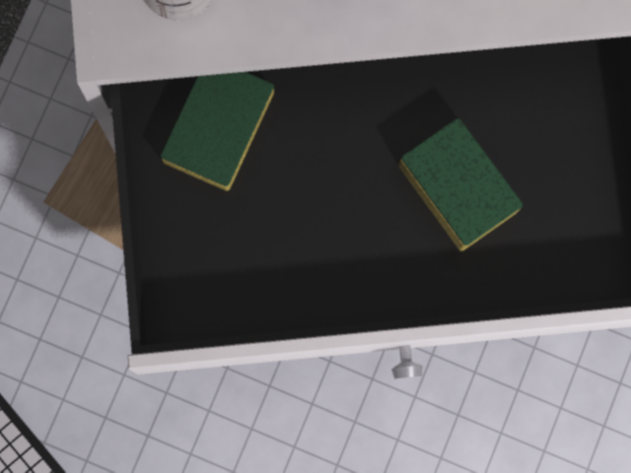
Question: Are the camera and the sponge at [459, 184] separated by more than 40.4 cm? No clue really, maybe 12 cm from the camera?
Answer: yes

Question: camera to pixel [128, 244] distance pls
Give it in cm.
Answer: 118.3 cm

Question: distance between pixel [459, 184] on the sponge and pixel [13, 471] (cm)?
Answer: 68.4 cm

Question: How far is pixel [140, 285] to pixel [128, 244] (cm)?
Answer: 5.8 cm

